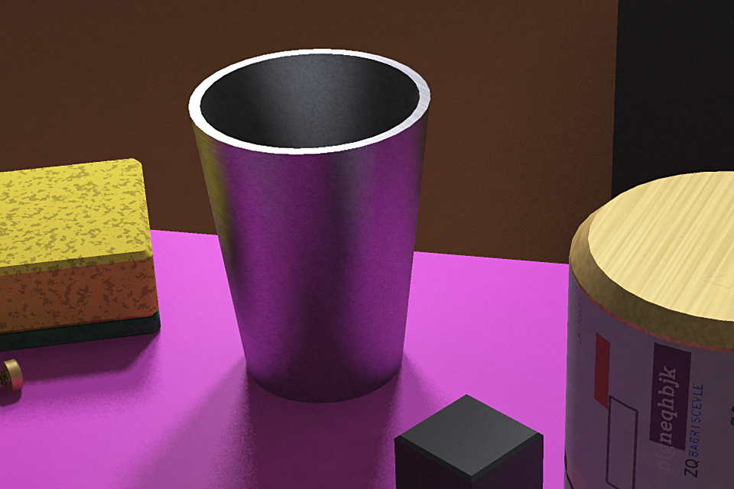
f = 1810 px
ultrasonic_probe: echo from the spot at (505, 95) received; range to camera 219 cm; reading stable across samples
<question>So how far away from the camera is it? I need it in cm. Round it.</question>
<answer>219</answer>
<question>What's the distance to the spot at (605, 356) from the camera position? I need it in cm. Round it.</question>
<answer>39</answer>
